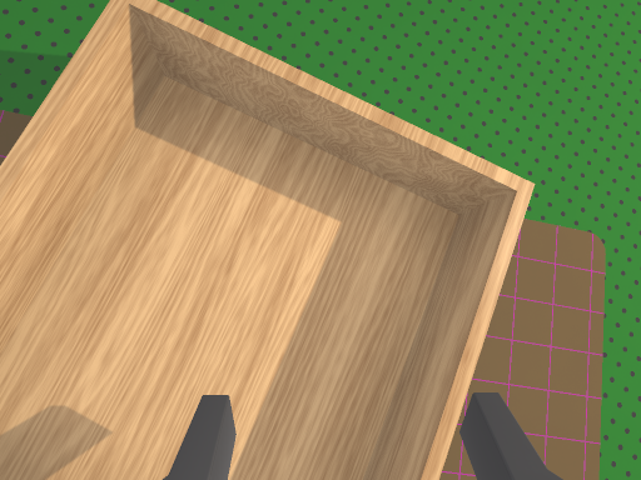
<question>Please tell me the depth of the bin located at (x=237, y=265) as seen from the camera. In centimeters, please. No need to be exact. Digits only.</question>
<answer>18</answer>
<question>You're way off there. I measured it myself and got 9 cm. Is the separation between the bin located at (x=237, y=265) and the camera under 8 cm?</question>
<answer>no</answer>
